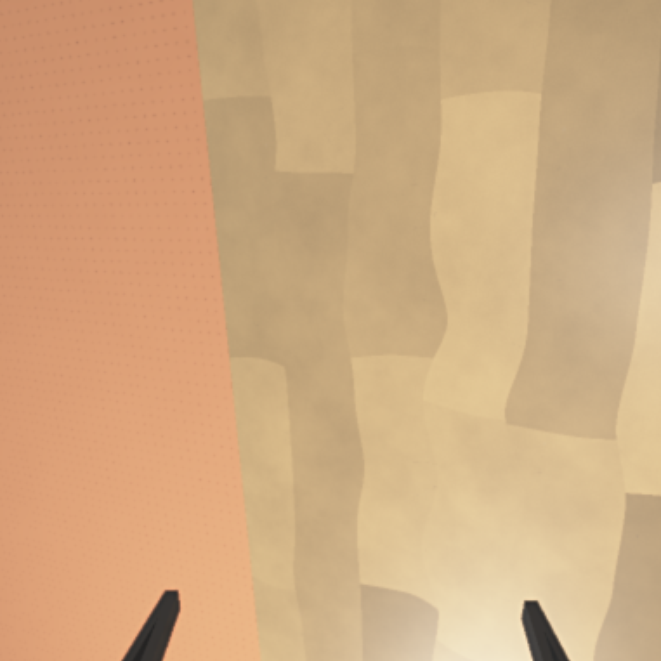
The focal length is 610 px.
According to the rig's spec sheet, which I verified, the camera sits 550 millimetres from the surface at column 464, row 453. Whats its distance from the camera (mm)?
550 millimetres
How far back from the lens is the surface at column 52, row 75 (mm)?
1920 millimetres
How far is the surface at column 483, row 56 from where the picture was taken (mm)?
460 millimetres
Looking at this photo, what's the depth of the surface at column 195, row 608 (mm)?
2292 millimetres
